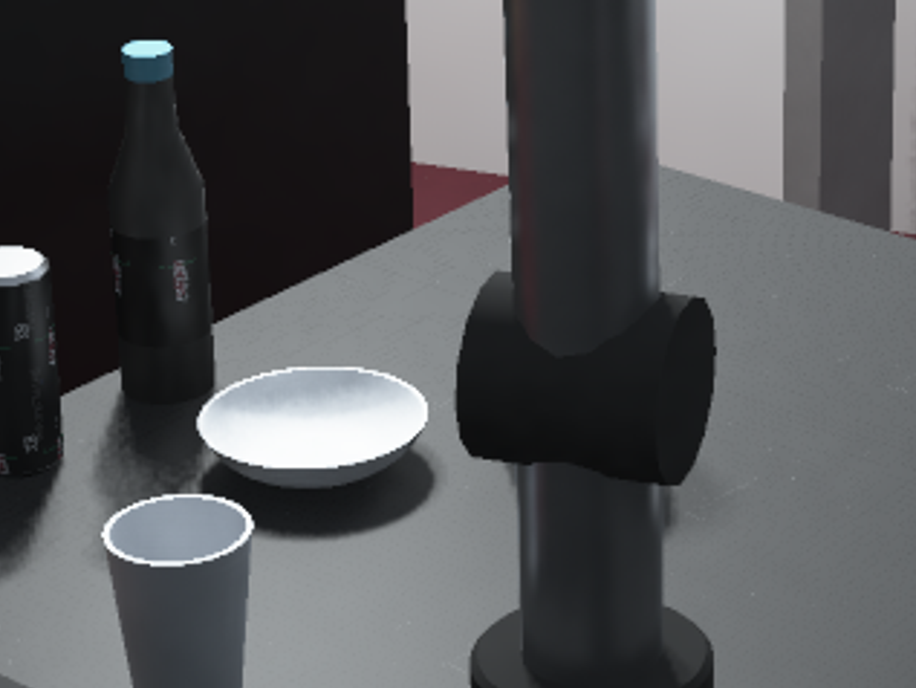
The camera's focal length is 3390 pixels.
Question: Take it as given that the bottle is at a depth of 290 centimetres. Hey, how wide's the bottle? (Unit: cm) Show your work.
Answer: Distance = 290.0 cm, as given
Endpoints: (110, 225), (202, 219)
Size in pixels = sqrt((202 - 110)**2 + (225 - 219)**2) = 92 px
Physical size = distance * size in pixels / focal length = 290.0 * 92 / 3390 = 7.9 cm
